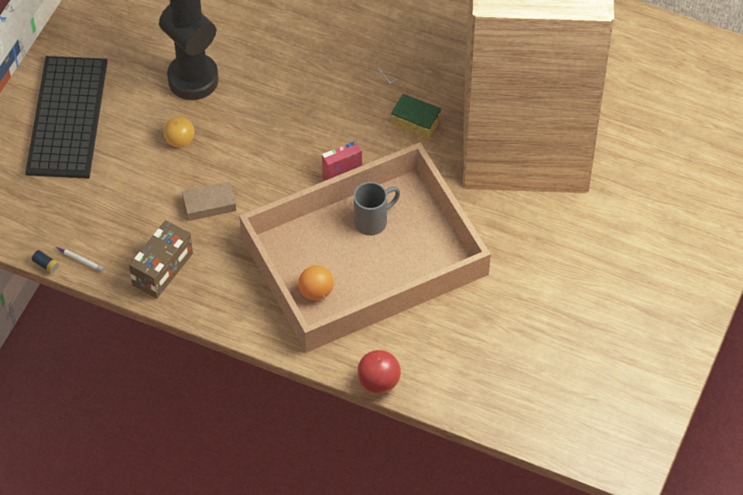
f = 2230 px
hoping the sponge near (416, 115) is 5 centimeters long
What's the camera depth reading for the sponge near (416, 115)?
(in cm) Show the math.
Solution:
Physical size ≈ 9.5 cm
Edge pixels: (395, 107), (437, 124)
Size in the image = √((437 - 395)² + (124 - 107)²) = 45 px
Distance from the camera = focal length · physical size / size in the image = 2230 · 9.5 / 45 = 470.8 cm
